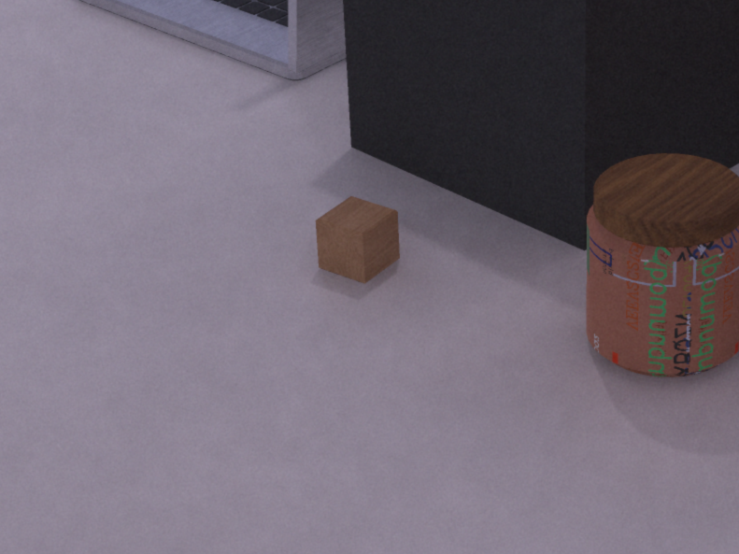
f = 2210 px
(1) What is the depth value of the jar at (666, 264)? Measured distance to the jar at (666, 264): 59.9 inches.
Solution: 59.9 inches
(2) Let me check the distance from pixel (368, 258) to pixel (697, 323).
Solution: 11 inches
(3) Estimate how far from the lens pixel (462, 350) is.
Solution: 63.8 inches
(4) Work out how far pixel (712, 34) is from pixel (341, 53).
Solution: 16.5 inches
